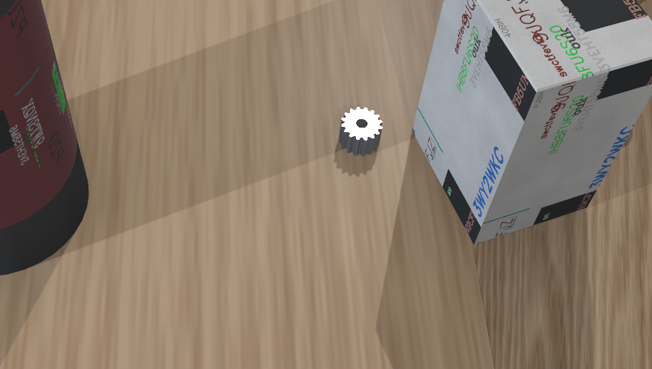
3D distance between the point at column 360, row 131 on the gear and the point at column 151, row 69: 125 mm
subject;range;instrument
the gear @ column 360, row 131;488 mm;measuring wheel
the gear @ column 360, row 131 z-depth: 488 mm
